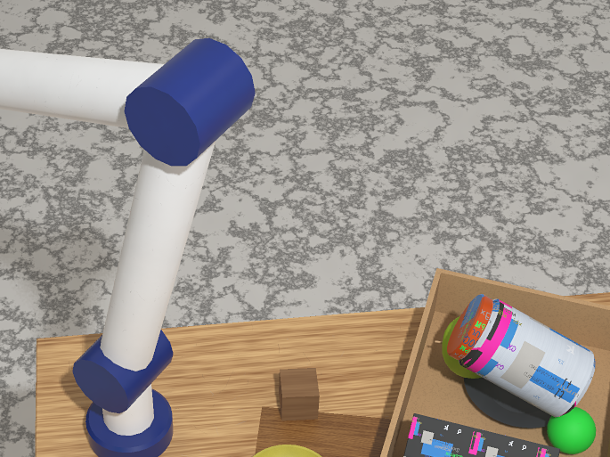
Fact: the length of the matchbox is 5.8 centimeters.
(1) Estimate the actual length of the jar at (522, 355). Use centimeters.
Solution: 17 centimeters.
